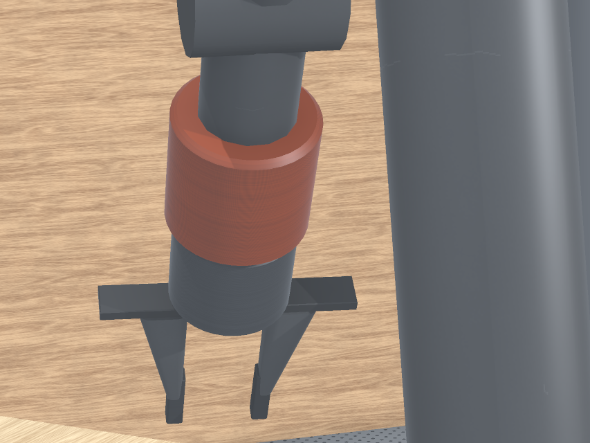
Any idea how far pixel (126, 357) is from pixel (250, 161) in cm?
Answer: 313.2 cm
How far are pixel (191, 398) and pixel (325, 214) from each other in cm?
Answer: 55.6 cm
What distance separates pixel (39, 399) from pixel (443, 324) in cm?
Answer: 345.9 cm
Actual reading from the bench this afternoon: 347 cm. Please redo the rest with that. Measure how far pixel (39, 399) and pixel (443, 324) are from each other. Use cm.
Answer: 347 cm
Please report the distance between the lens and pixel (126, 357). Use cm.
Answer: 376.2 cm
